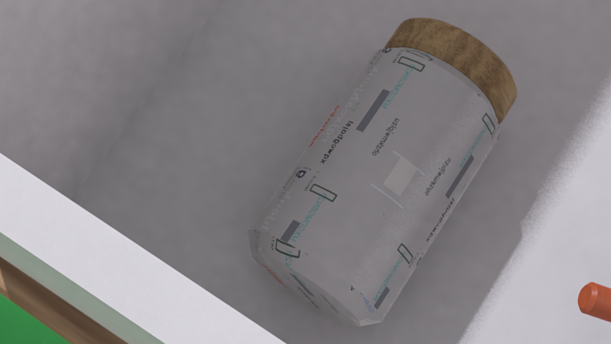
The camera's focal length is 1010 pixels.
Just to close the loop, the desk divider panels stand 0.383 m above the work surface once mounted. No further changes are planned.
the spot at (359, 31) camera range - 0.448 m.
